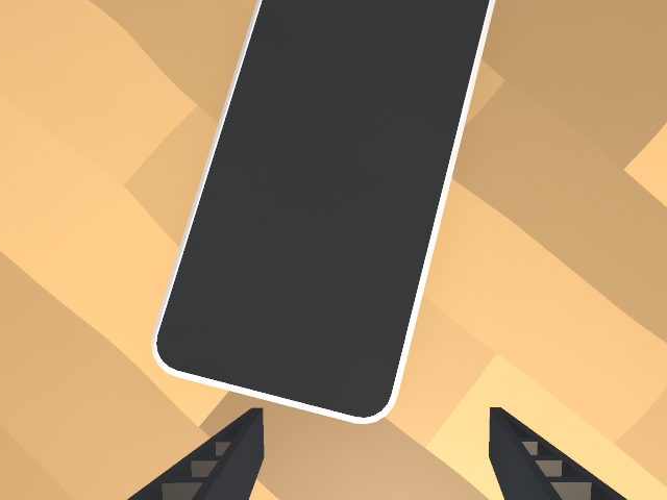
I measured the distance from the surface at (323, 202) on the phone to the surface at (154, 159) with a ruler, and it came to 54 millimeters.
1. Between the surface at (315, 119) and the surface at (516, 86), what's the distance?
65 millimeters
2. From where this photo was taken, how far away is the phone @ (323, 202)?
153 millimeters
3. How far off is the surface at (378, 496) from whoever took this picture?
150 millimeters
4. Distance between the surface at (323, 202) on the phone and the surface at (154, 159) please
54 millimeters
